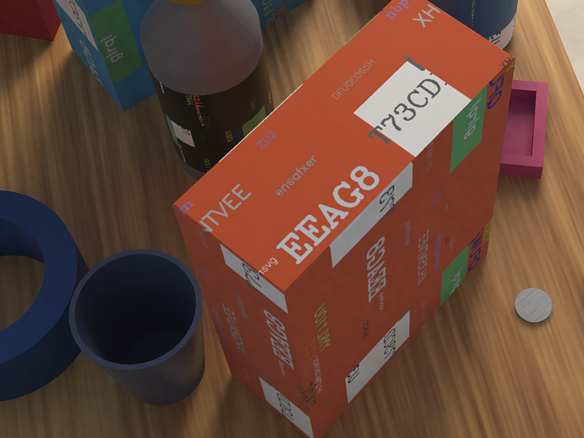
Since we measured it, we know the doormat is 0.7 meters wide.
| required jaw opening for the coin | 0.022 meters |
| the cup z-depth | 0.66 meters |
